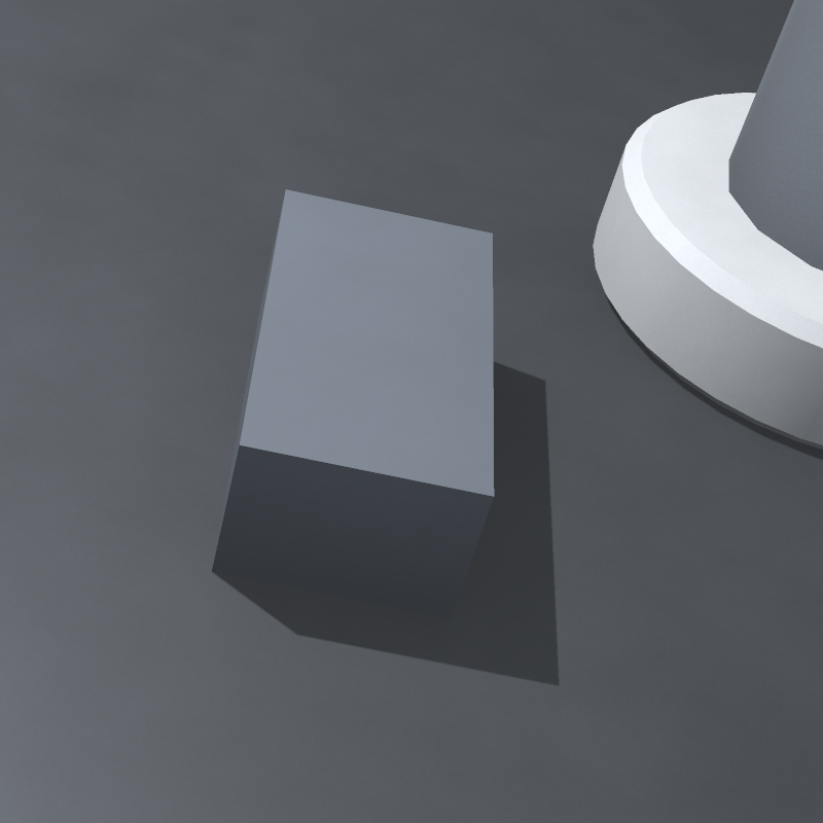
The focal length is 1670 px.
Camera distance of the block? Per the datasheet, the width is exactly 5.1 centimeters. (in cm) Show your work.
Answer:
Actual size ≈ 5.1 cm (as stated)
Endpoints: (247, 380), (493, 428)
Size in the image = √((493 - 247)² + (428 - 380)²) = 251 px
Depth = focal length · actual size / size in the image = 1670 · 5.1 / 251 = 33.9 cm
